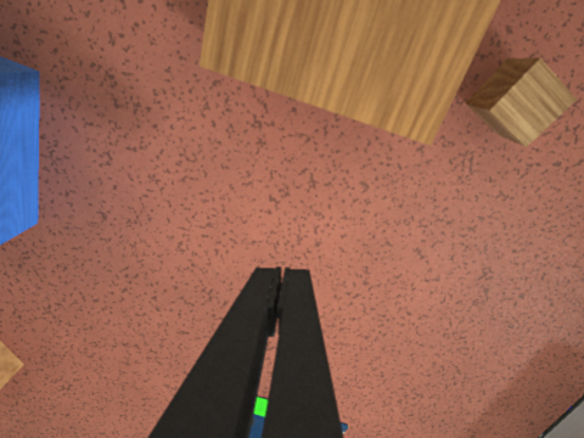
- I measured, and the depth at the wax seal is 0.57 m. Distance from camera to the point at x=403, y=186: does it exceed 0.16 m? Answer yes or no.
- No
